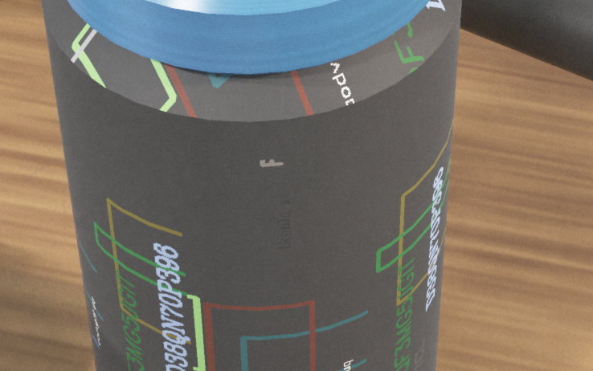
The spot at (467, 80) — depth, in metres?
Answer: 0.452
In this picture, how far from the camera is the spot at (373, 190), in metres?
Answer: 0.27
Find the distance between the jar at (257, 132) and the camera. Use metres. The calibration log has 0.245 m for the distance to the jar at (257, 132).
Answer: 0.245
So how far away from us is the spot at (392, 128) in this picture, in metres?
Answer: 0.255
